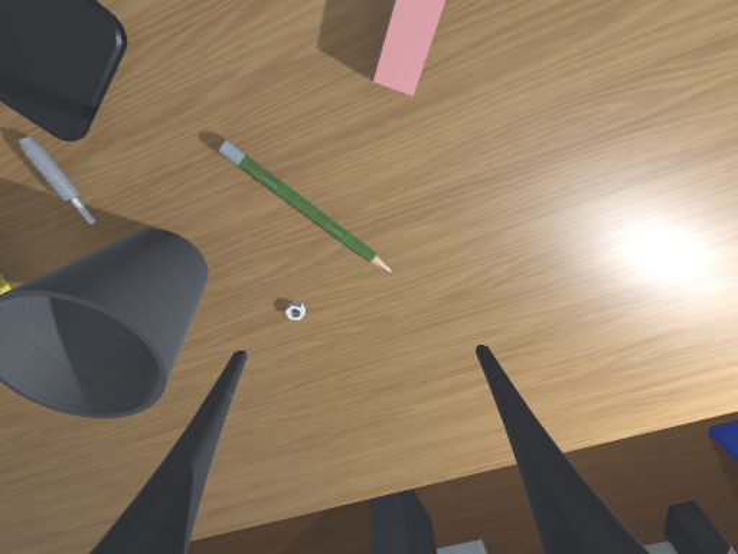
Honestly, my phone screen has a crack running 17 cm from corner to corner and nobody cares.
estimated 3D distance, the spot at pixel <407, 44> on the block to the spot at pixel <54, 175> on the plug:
21.2 cm
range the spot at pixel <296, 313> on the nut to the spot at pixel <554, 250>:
19.9 cm
